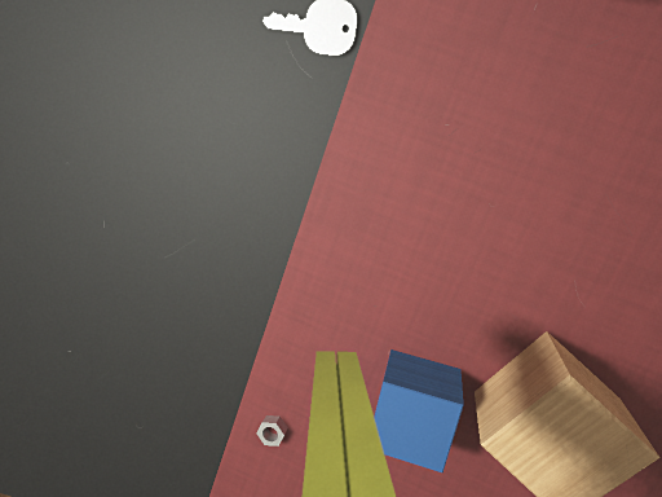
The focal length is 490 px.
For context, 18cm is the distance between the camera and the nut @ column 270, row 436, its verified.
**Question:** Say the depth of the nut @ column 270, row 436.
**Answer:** 18cm

